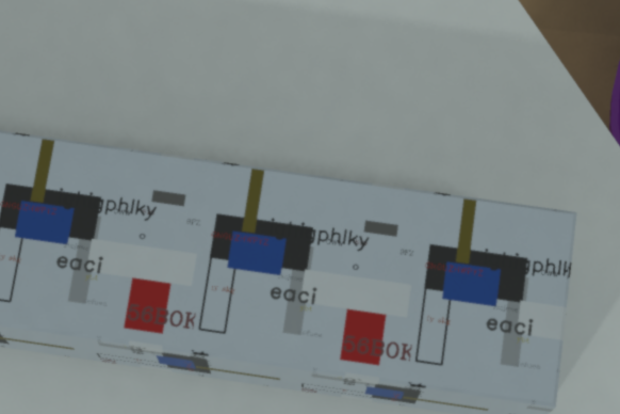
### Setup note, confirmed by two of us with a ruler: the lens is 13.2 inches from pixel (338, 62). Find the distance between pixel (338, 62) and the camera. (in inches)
13.2 inches

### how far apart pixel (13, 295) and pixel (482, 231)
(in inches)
3.2 inches

